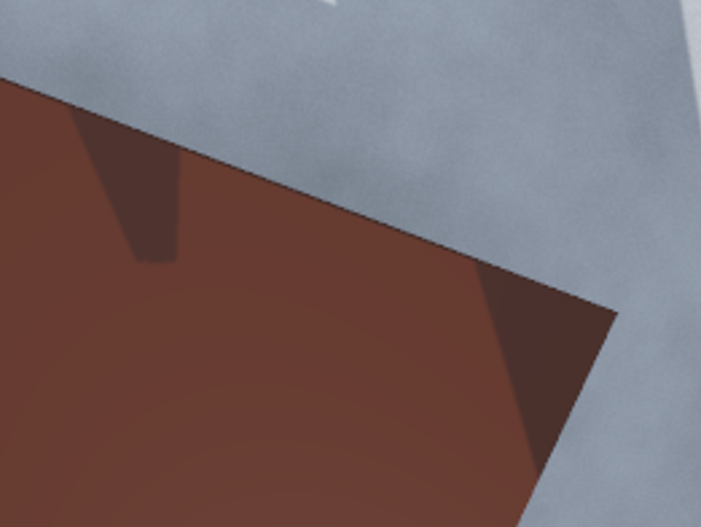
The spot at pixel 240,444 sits 15cm from the camera.
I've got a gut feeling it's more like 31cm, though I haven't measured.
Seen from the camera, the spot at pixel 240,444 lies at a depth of 15cm.
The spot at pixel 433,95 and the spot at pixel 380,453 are 9cm apart.
